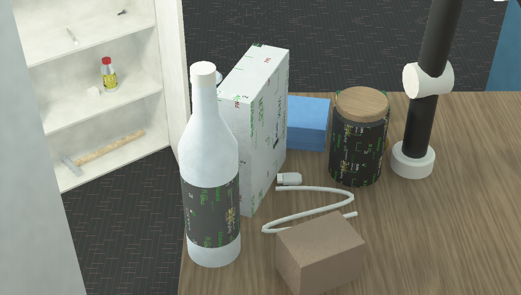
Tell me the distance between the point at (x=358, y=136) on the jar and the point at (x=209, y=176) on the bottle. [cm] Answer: 27
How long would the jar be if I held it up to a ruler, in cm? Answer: 15.8
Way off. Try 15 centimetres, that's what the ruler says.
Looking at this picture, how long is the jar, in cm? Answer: 15
